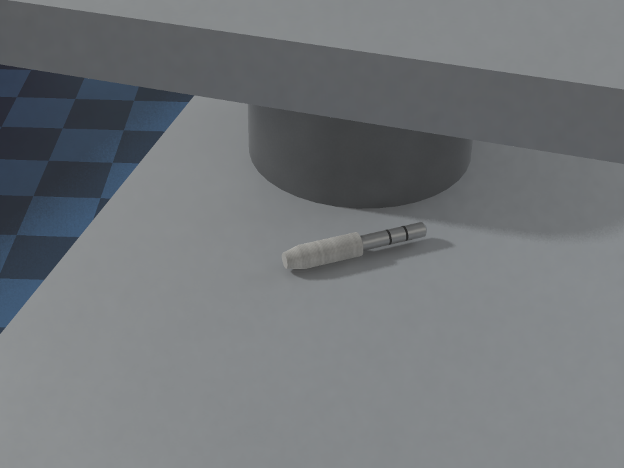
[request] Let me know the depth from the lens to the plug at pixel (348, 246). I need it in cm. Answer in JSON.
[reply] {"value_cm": 45.7}
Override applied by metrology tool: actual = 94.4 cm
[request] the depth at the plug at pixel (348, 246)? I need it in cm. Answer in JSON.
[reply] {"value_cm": 94.4}
